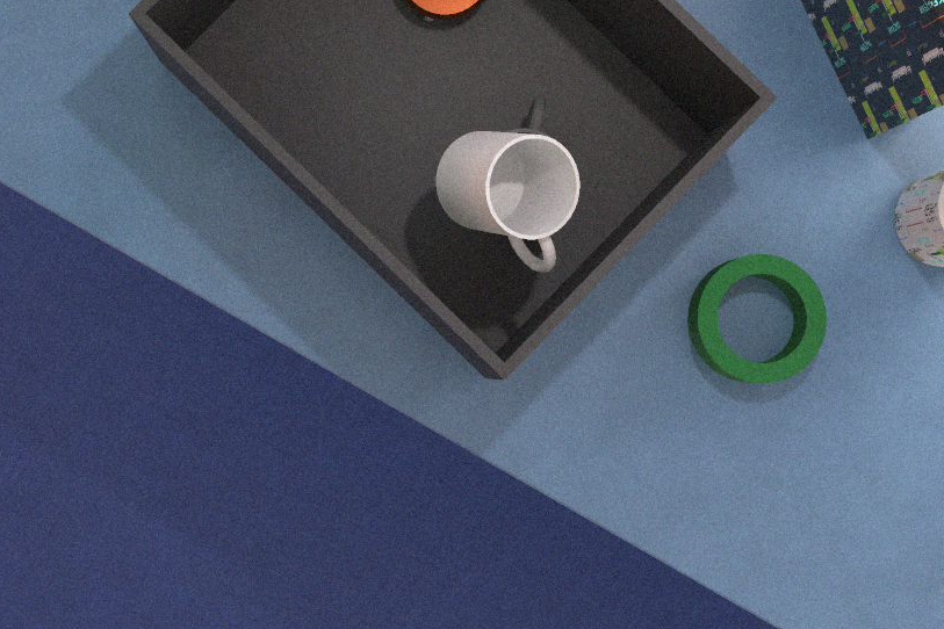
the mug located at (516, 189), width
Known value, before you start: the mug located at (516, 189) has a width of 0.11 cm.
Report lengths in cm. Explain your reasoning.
0.11 cm can't be right, so I'll go by the picture.
Depth ≈ 142.5 cm
Opposite edges: (449, 146), (568, 219)
Size in the image = √((568 − 449)² + (219 − 146)²) = 140 px
Focal length ≈ 1810 px
True size = depth × size in the image ÷ focal length = 142.5 × 140 ÷ 1810 = 11.0 cm
